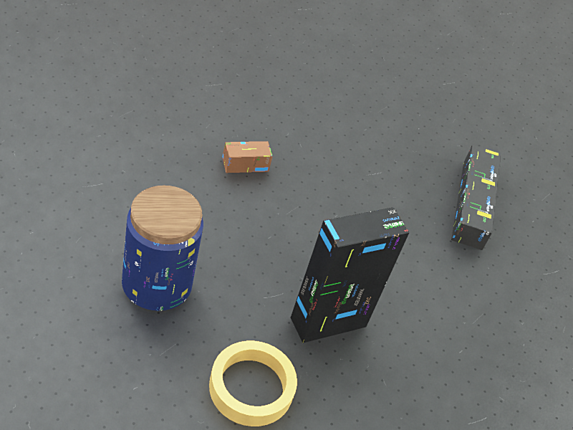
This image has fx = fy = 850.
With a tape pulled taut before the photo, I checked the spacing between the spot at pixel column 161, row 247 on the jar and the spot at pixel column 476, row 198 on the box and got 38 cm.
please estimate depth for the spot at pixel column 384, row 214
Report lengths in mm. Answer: 725 mm
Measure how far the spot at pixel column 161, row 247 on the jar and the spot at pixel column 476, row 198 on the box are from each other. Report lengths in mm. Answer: 380 mm
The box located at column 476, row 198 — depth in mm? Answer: 928 mm
